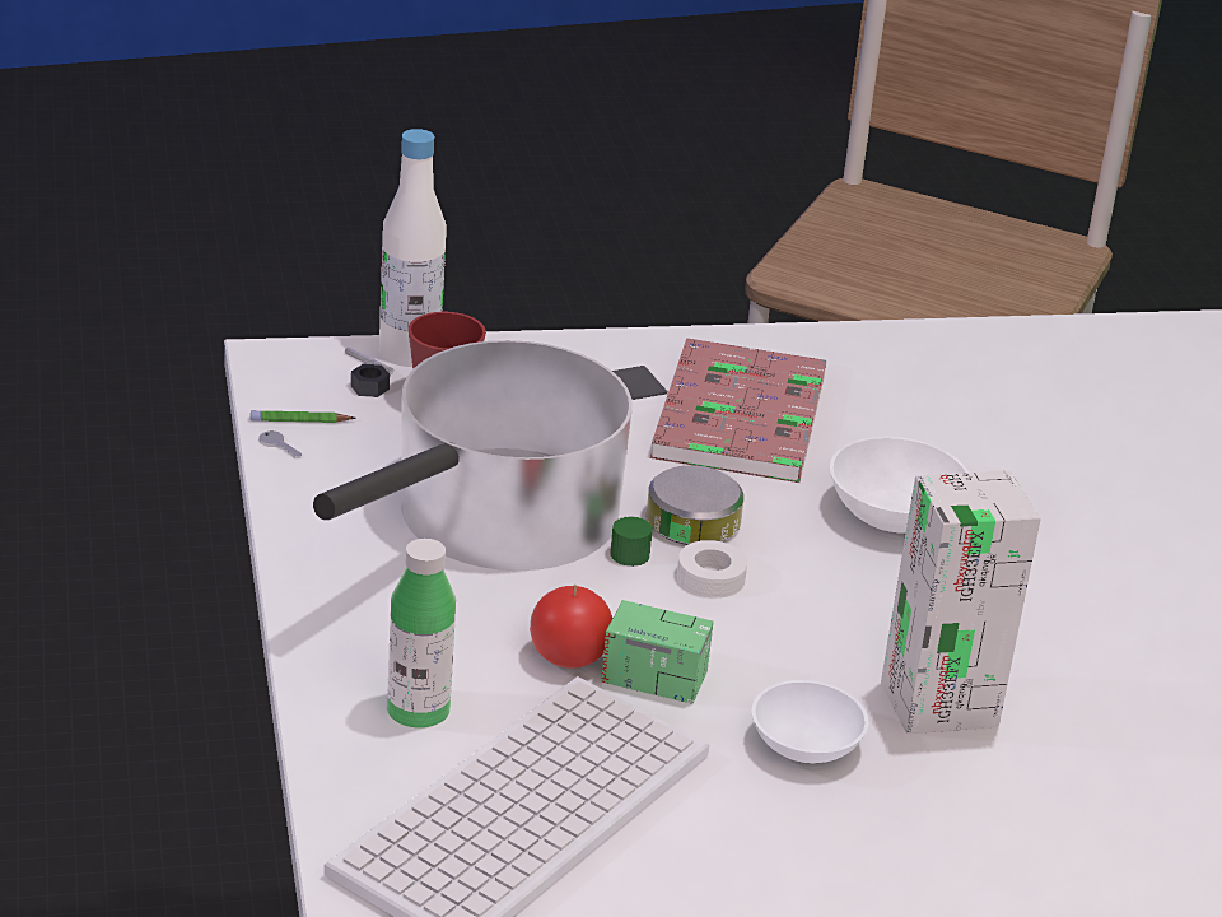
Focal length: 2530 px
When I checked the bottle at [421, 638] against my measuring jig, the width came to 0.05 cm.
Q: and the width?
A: It looks closer to 0.05 m, so I'd double-check that 0.05 cm.
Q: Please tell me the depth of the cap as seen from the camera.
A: around 2.17 m
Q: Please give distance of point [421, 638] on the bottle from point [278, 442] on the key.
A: around 0.44 m
